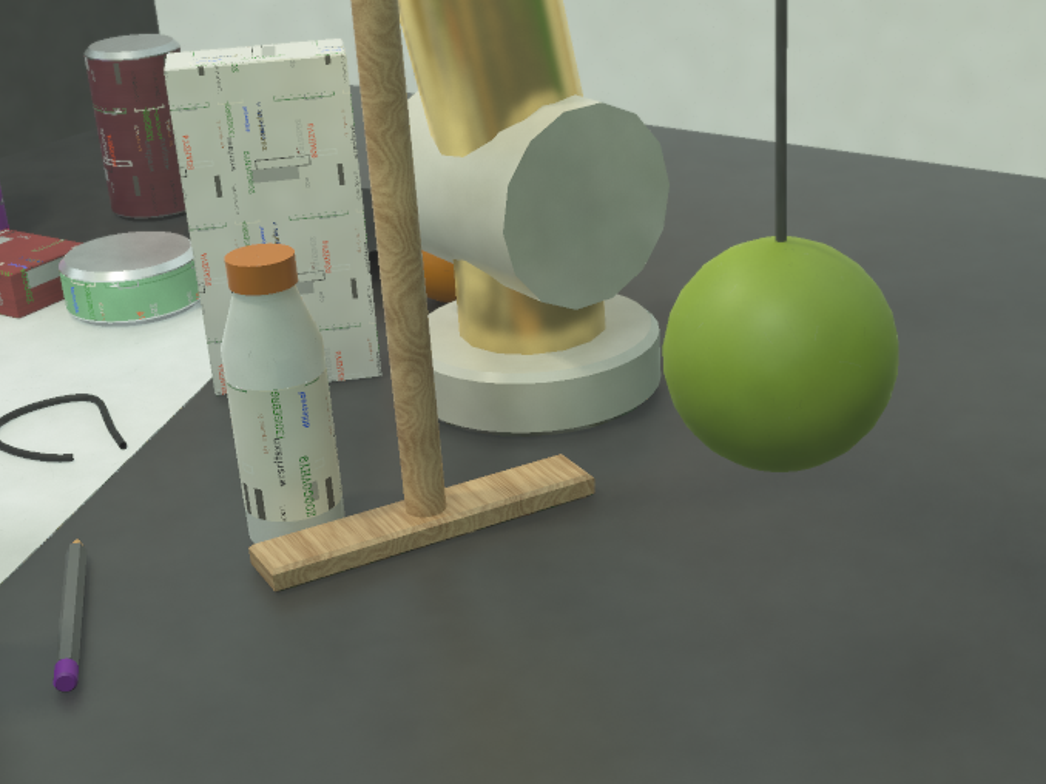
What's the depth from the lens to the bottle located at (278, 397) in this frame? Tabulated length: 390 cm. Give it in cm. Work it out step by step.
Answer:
390 cm can't be right, so I'll go by the picture.
Actual size ≈ 12.9 cm
Edges: (256, 244), (299, 529)
Apparent size = √((299 − 256)² + (529 − 244)²) = 288 px
Focal length ≈ 1700 px
Distance from the camera = focal length × actual size ÷ apparent size = 1700 × 12.9 ÷ 288 = 76.1 cm
